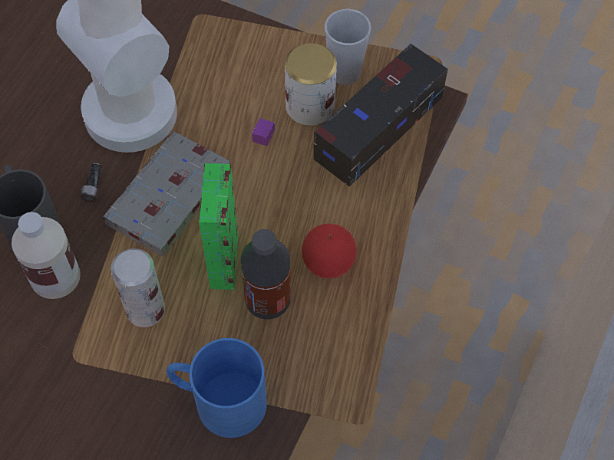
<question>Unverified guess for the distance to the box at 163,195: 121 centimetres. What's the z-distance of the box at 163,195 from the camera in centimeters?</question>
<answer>146</answer>
